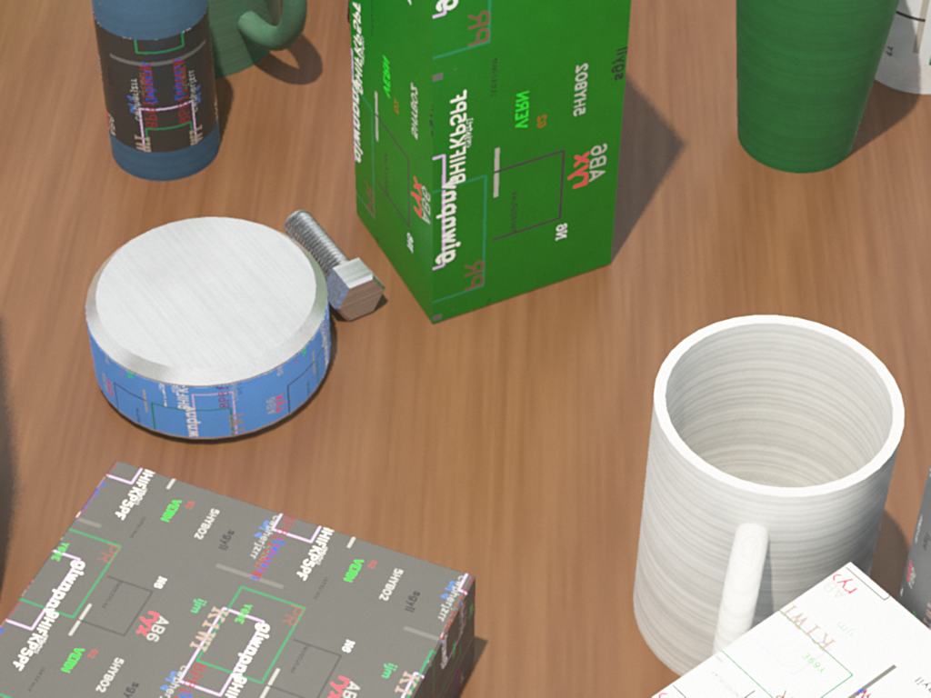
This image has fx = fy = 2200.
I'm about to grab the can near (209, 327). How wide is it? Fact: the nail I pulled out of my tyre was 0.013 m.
roughly 0.083 m
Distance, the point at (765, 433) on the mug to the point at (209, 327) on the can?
approx 0.195 m
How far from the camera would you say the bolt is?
It's roughly 0.803 m from the lens.
